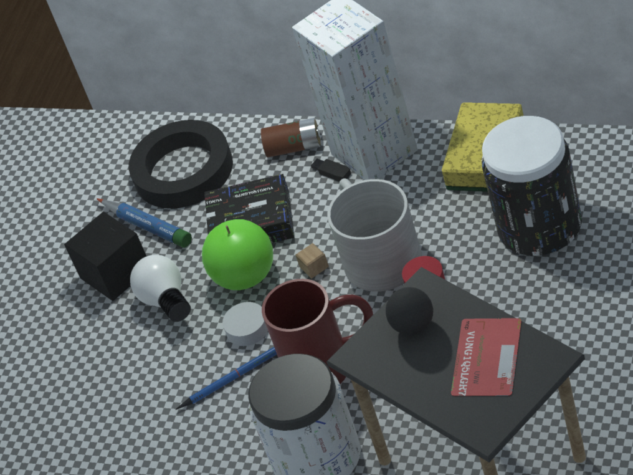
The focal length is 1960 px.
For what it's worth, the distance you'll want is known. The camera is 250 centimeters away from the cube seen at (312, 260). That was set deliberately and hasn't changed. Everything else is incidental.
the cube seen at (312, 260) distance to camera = 250 centimeters.
